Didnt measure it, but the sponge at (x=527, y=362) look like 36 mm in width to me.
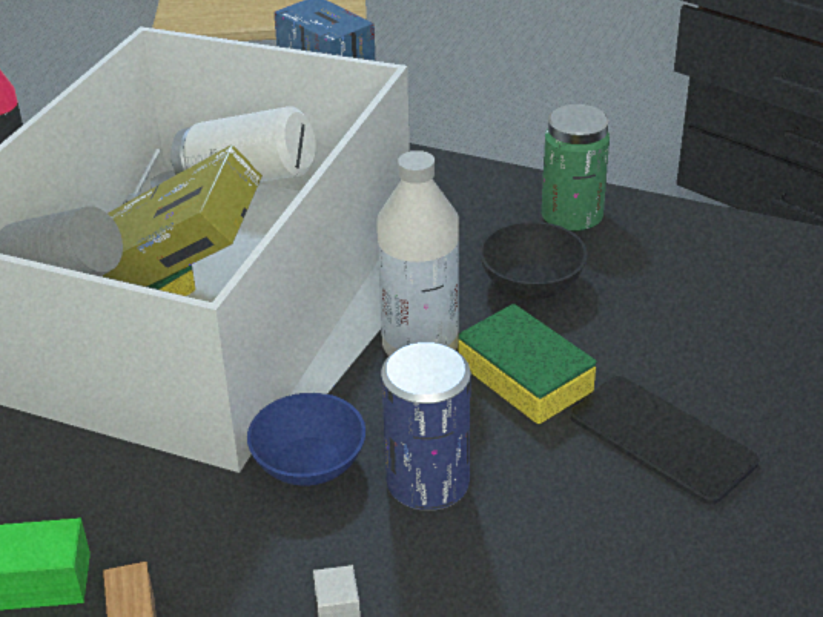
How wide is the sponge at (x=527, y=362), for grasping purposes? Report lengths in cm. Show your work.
Depth ≈ 107.3 cm
Endpoints: (502, 395), (550, 329)
Apparent span = √((550 - 502)² + (395 - 329)²) = 82 px
Focal length ≈ 1250 px
Real span = depth × apparent span / focal length = 107.3 × 82 / 1250 = 7.0 cm
